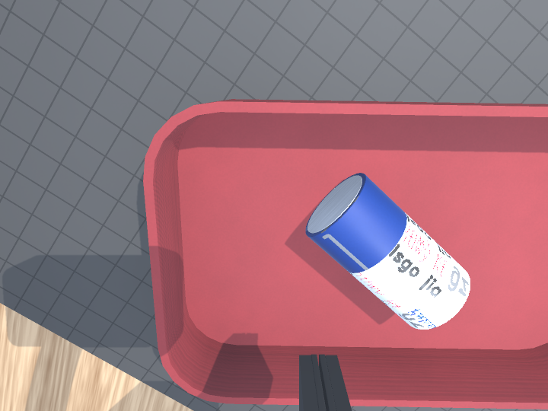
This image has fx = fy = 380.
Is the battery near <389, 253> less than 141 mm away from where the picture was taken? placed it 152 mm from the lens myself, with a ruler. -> no
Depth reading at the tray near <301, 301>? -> Depth: 200 mm.
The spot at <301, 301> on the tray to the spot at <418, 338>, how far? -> 69 mm
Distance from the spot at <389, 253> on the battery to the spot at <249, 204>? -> 70 mm
